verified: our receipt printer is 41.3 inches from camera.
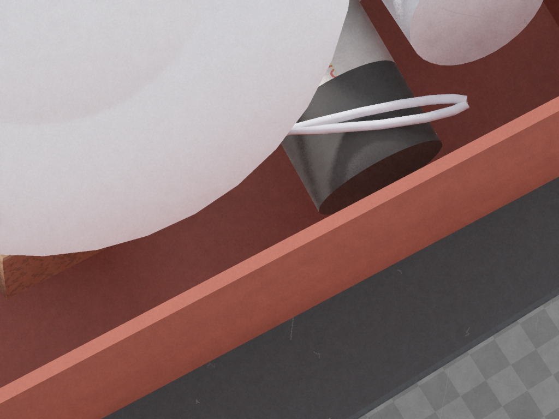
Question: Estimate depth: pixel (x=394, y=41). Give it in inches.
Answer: I'd say 26.3 inches.

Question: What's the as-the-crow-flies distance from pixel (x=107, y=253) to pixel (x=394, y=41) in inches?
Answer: Around 6.8 inches.

